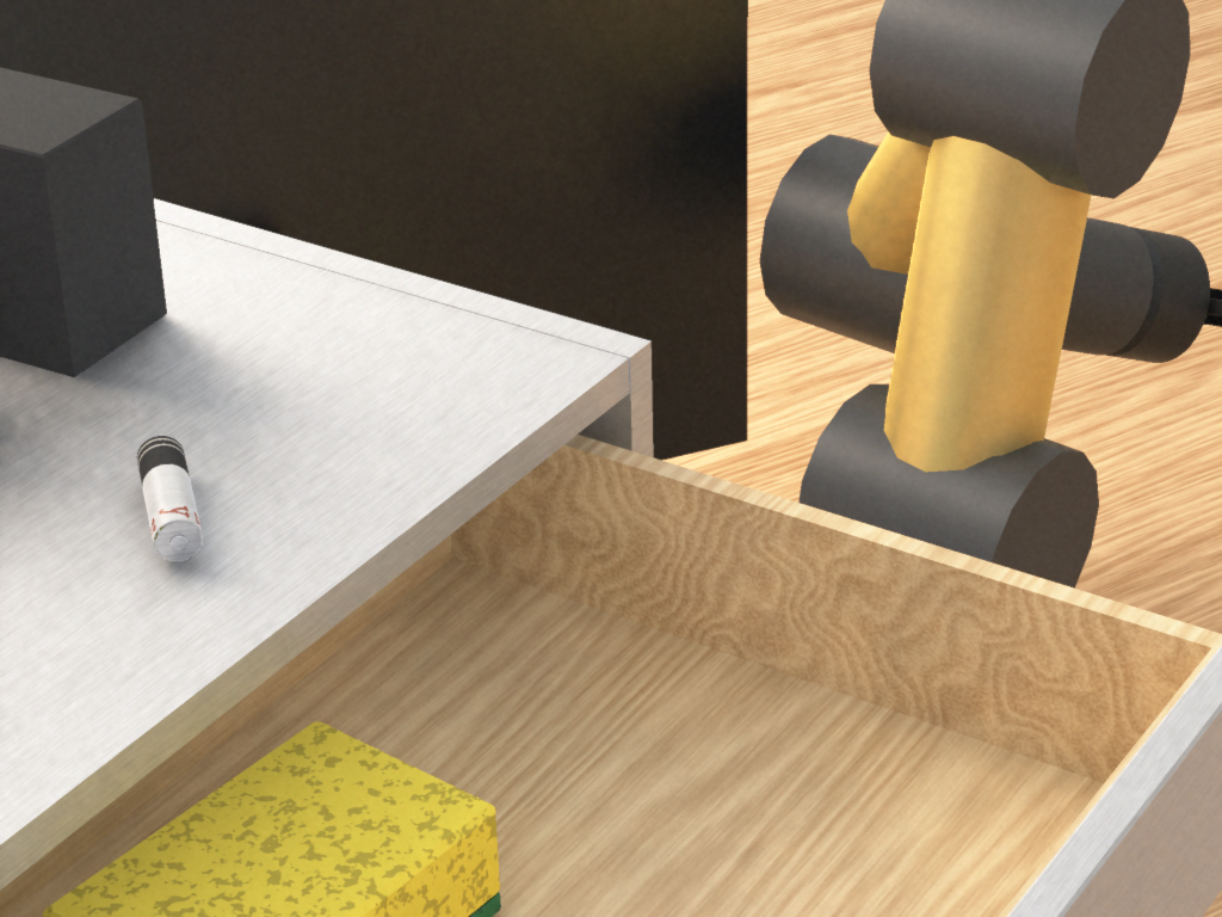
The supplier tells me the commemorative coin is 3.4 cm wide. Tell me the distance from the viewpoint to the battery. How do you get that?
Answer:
Actual span ≈ 1.4 cm
Edges: (145, 503), (192, 493)
Apparent span = √((192 − 145)² + (503 − 493)²) = 48 px
Focal length ≈ 2790 px
Depth = focal length × actual span / apparent span = 2790 × 1.4 / 48 = 81.4 cm
